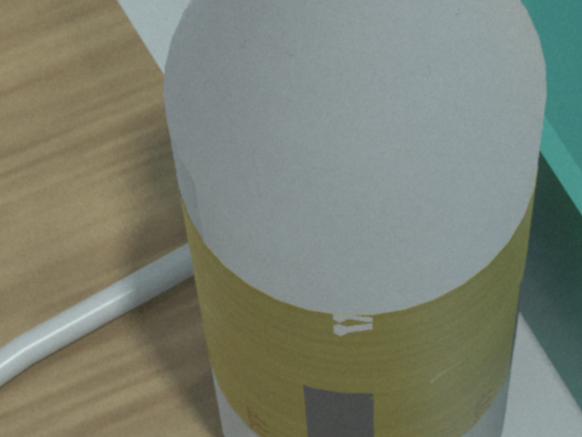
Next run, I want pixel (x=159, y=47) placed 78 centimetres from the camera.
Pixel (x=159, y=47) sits 53 centimetres from the camera.
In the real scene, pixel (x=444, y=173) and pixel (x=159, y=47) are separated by 19 centimetres, point to point.
